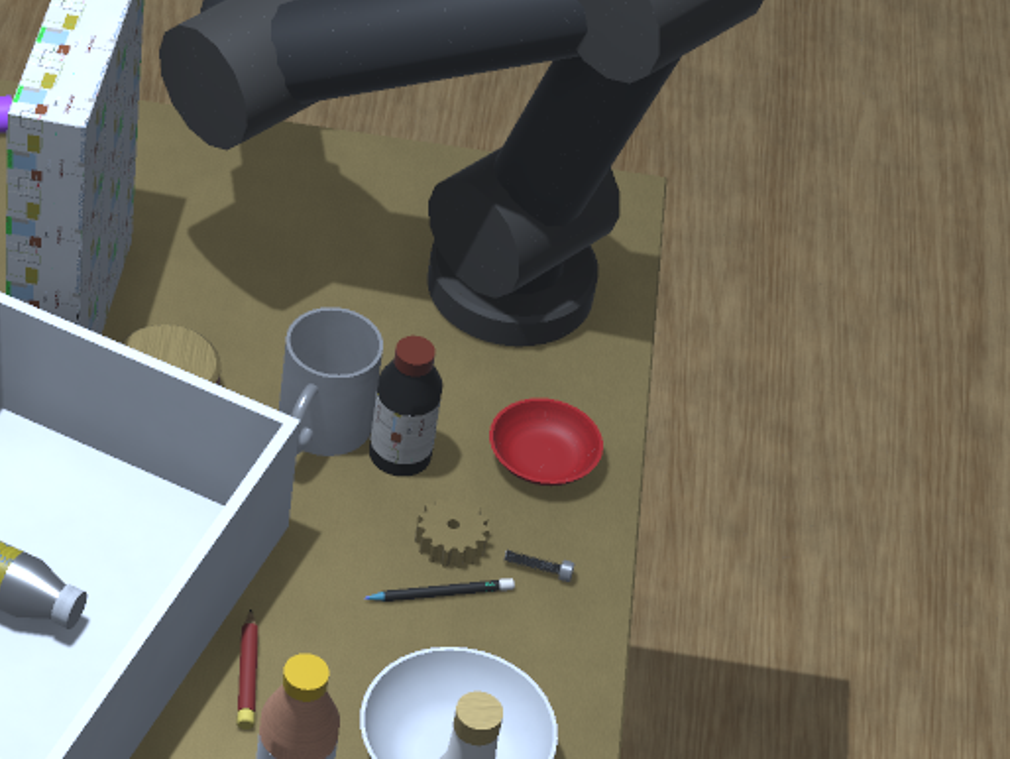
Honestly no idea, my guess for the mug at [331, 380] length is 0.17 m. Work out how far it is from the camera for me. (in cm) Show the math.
Actual size ≈ 11.4 cm
Edge pixels: (322, 455), (338, 309)
Size in the image = sqrt((338 - 322)^2 + (455 - 309)^2) = 147 px
Focal length ≈ 3120 px
Depth = focal length * actual size / size in the image = 3120 * 11.4 / 147 = 242.0 cm
